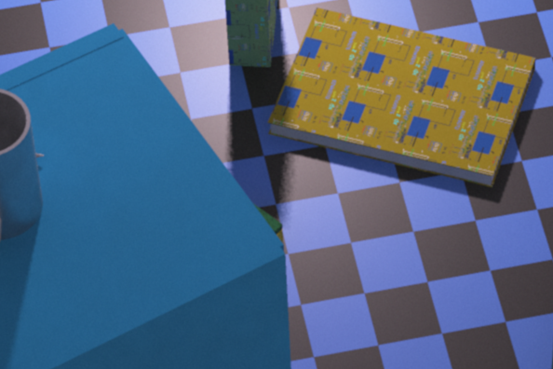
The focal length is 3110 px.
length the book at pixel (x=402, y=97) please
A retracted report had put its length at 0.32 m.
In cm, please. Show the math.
Depth ≈ 285.2 cm
Opposite edges: (291, 69), (514, 122)
Size in pixels = √((514 - 291)² + (122 - 69)²) = 229 px
True size = depth · size in pixels / focal length = 285.2 · 229 / 3110 = 21.0 cm
